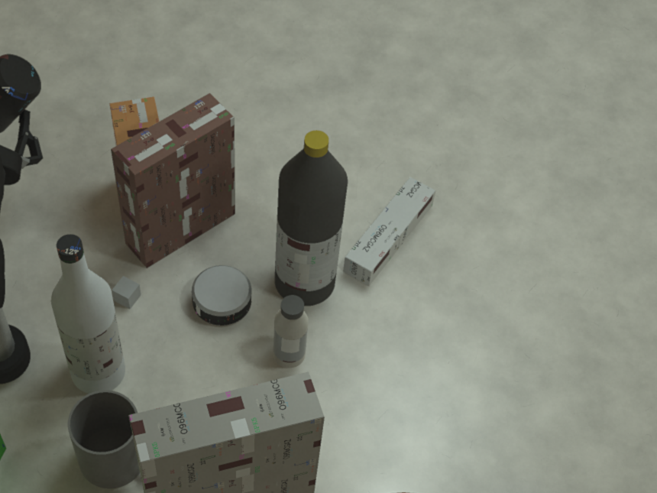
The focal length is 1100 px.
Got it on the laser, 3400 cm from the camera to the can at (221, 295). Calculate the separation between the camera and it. 3400 cm can't be right. It looks like about 155 cm.
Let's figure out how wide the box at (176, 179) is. 18 cm
